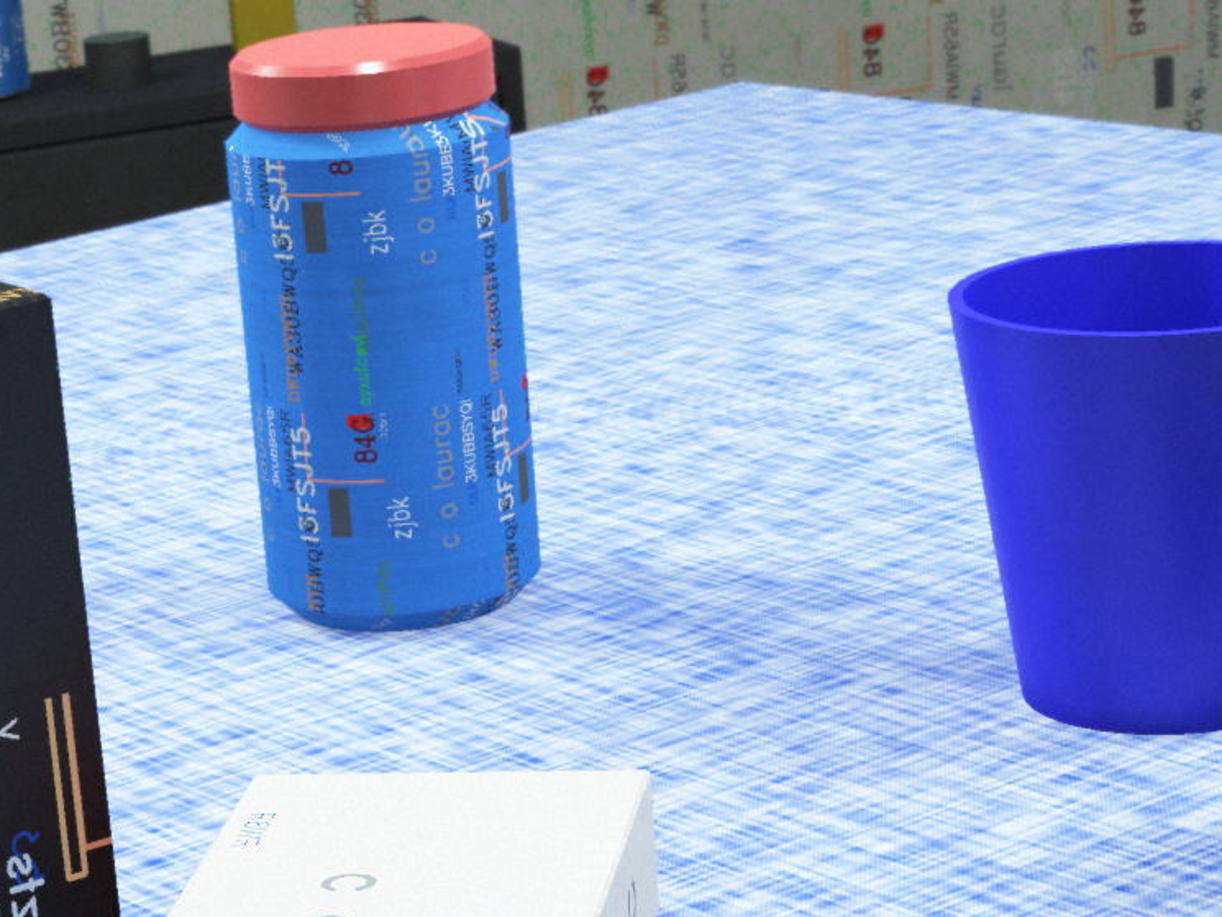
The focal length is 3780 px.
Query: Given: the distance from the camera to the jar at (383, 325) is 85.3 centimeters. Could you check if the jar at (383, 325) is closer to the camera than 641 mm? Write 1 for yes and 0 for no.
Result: 0
